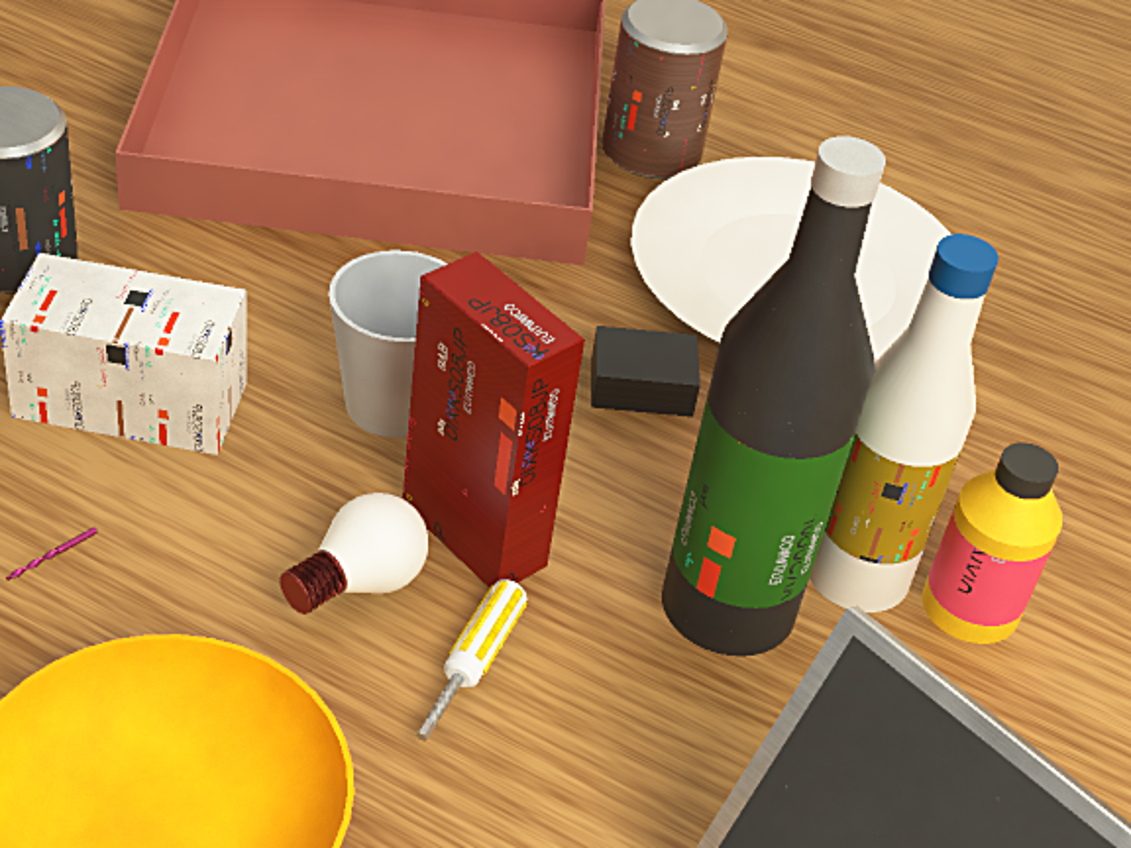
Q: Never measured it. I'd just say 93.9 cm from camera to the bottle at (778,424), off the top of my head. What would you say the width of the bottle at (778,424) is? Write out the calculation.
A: Distance from the camera: about 88.4 cm
Edges: (714, 373), (859, 417)
Size in pixels = sqrt((859 - 714)^2 + (417 - 373)^2) = 152 px
Focal length: about 1820 px
Actual size = distance from the camera * size in pixels / focal length = 88.4 * 152 / 1820 = 7.4 cm
